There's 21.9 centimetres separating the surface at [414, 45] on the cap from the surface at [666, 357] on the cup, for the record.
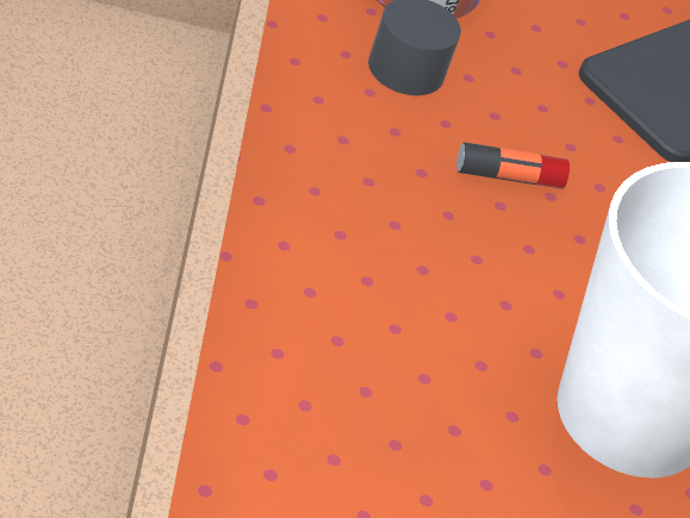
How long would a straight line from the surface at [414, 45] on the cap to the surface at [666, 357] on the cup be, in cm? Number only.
21.9

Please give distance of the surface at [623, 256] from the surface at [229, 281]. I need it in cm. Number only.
16.3

